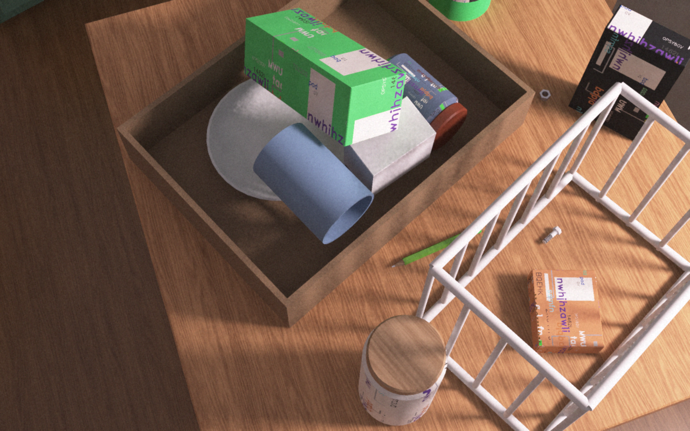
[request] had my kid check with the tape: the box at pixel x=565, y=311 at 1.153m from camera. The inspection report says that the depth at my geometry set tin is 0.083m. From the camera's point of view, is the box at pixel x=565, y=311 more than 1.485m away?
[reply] no
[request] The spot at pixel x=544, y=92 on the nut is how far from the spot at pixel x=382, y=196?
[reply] roughly 0.311m
